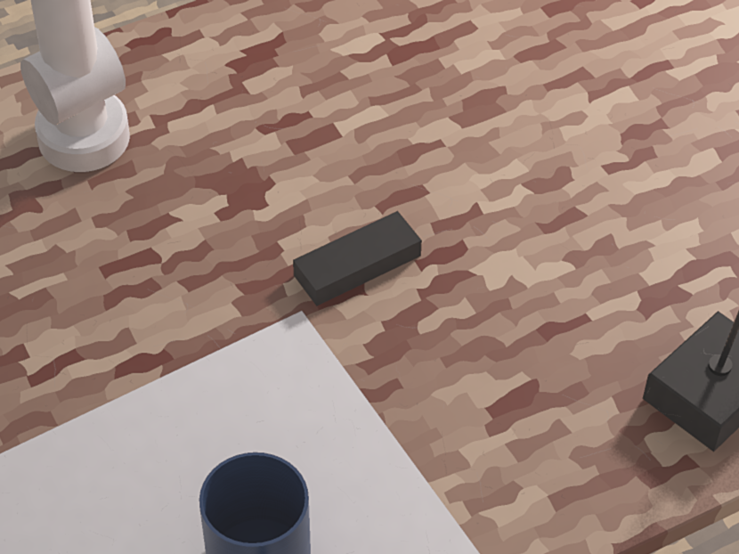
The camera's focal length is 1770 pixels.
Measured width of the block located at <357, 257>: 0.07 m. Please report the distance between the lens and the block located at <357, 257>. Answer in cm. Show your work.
True size ≈ 7.0 cm (your figure)
Edge pixels: (346, 234), (368, 280)
Apparent size = √((368 - 346)² + (280 - 234)²) = 51 px
Distance = focal length × true size / apparent size = 1770 × 7.0 / 51 = 242.9 cm
